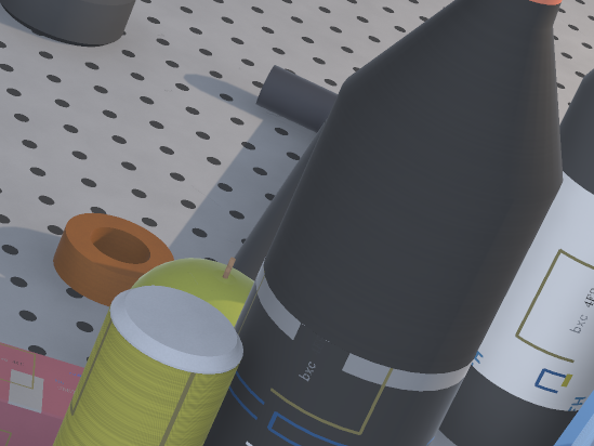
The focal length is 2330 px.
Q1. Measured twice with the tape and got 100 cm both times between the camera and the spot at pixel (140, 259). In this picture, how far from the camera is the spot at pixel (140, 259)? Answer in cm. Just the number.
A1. 100

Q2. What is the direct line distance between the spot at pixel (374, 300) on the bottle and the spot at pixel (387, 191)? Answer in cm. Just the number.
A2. 3.6

